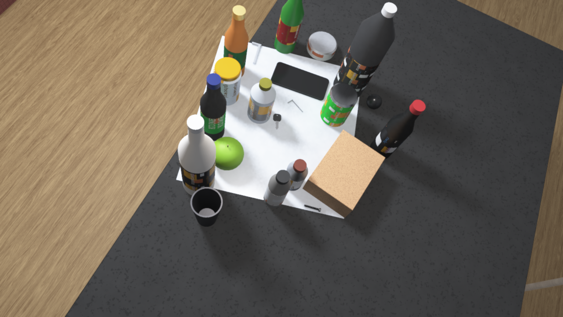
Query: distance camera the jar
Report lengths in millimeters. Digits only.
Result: 1003
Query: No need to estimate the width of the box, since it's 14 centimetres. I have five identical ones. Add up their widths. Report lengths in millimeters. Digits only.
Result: 700
